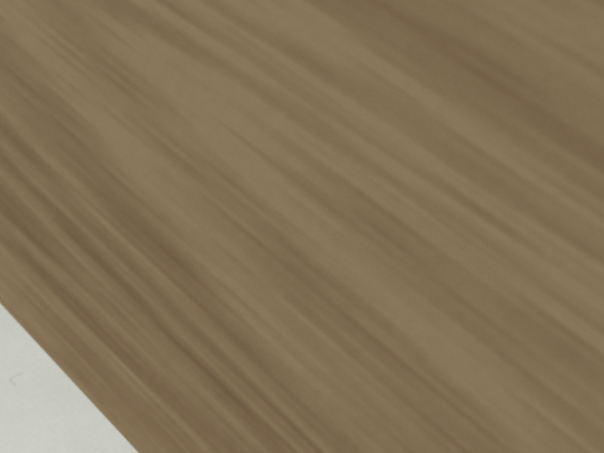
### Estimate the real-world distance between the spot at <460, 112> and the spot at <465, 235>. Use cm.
around 1.7 cm

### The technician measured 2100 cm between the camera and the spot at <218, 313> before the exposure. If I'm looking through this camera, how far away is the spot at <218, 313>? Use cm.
About 31 cm, going by the photo. Is 2100 cm a typo?

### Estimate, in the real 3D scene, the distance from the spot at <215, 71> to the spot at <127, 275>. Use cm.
around 6.4 cm

